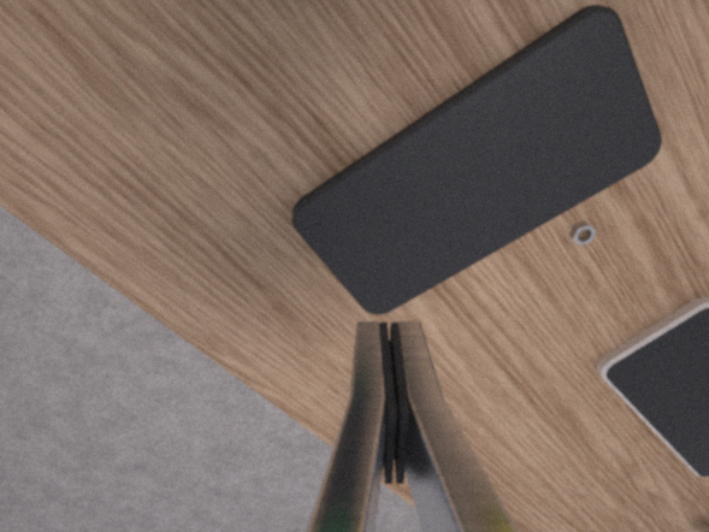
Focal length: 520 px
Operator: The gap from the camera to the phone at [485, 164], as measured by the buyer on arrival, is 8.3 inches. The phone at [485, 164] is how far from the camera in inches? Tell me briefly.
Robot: Depth: 8.3 inches.
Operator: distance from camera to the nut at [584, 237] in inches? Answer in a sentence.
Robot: It's 9.4 inches away.
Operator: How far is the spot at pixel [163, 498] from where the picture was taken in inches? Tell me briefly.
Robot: Depth: 58.3 inches.
